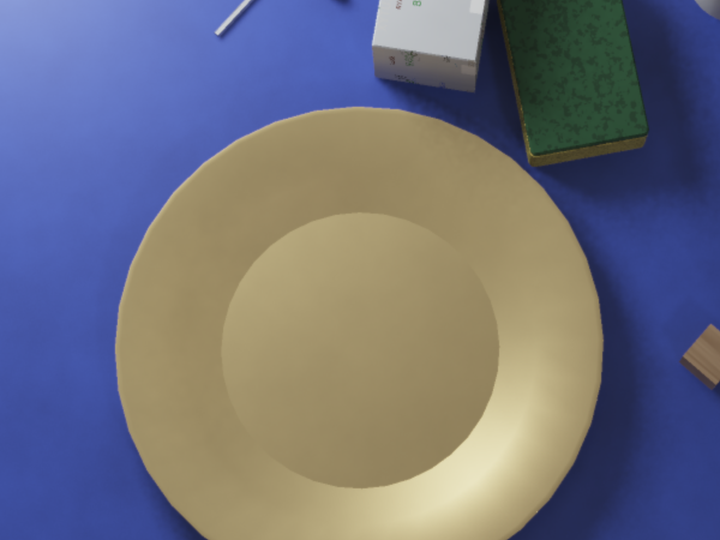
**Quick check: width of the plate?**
approximately 0.26 meters

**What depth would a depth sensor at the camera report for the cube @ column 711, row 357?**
approximately 1.45 meters

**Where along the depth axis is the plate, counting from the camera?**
approximately 1.46 meters

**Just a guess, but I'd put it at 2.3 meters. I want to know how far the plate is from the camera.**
approximately 1.46 meters

